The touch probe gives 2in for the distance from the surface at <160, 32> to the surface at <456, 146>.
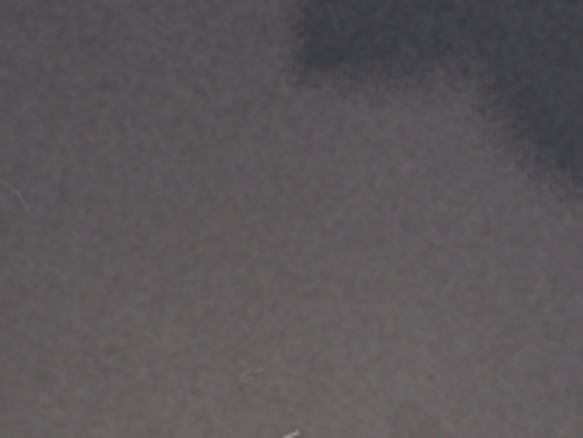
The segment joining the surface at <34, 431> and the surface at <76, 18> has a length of 2.9in.
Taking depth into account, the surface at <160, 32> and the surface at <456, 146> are 2in apart.
